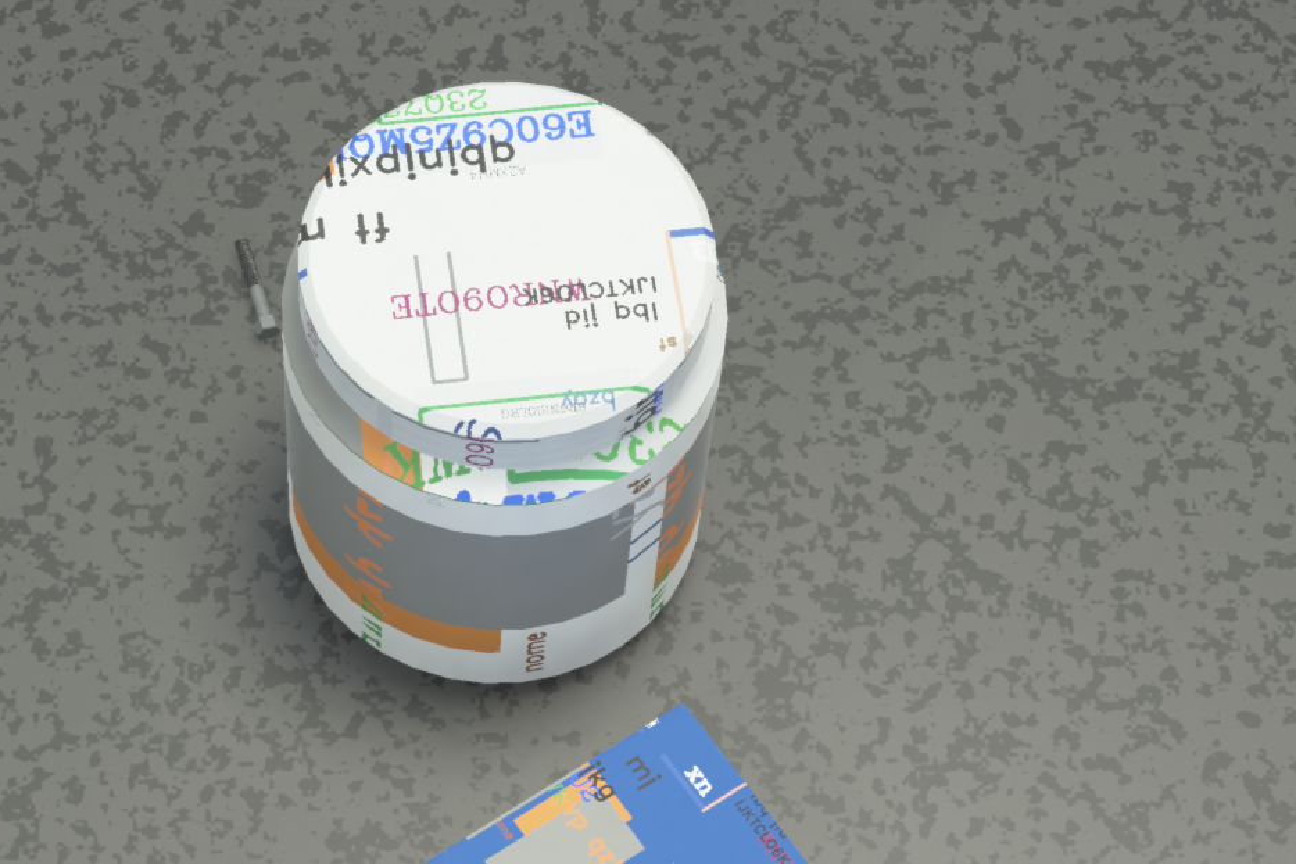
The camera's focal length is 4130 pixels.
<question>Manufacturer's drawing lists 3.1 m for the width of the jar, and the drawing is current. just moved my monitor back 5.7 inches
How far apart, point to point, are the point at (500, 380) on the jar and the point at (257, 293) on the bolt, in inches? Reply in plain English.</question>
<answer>I get 5.1 inches.</answer>
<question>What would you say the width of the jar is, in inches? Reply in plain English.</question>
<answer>Roughly 3.1 inches. The 3.1 m figure must have the wrong number or unit.</answer>
